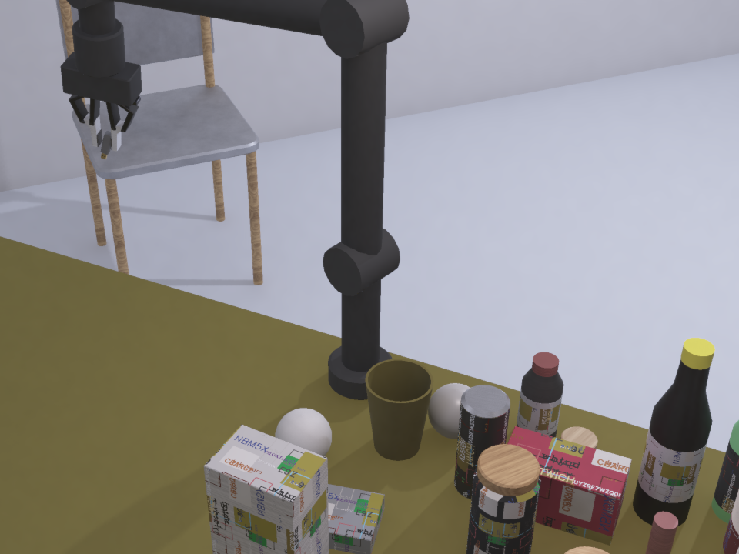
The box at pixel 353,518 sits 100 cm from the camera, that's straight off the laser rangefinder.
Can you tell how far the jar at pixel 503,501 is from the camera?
91.2 cm
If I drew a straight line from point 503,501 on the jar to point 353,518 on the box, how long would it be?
16.1 cm
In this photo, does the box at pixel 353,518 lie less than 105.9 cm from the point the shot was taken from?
yes
